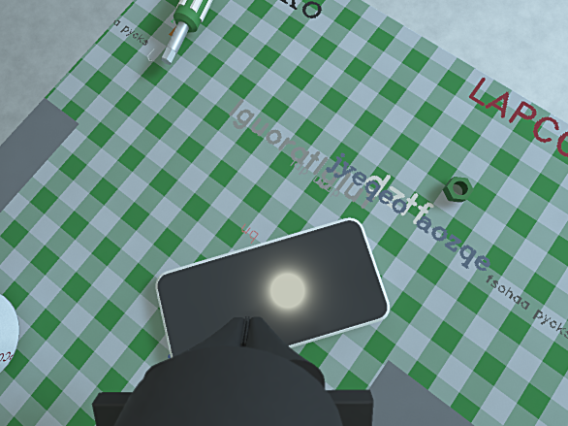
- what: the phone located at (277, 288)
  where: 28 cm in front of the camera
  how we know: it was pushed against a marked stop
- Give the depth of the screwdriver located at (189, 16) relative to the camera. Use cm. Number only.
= 31.8
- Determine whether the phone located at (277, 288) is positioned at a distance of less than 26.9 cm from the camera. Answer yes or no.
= no
